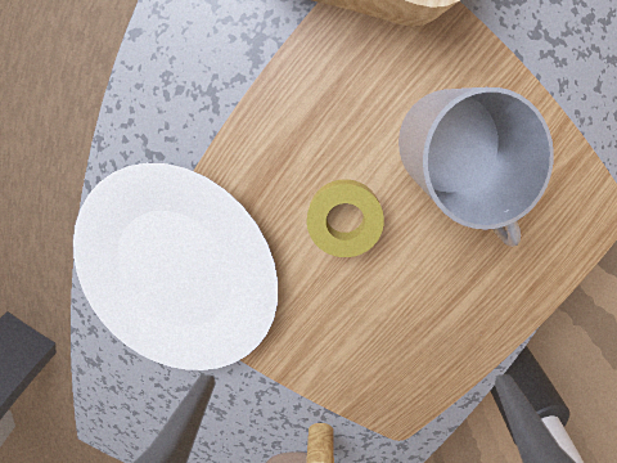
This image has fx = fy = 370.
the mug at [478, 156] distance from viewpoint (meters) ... 0.29
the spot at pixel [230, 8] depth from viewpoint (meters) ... 0.27
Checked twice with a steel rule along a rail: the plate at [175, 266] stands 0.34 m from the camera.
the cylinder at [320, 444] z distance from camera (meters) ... 0.38
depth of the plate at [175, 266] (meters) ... 0.34
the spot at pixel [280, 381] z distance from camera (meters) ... 0.39
